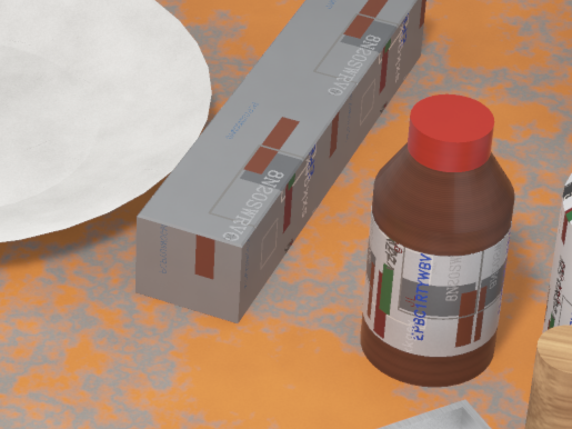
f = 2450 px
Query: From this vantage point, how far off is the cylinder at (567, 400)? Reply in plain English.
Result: Measured from the camera, the cylinder at (567, 400) is 86 centimeters away.
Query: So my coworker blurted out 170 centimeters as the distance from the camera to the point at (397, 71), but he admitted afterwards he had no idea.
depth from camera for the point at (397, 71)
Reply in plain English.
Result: The range from the camera to the point at (397, 71) is 106.2 centimeters.
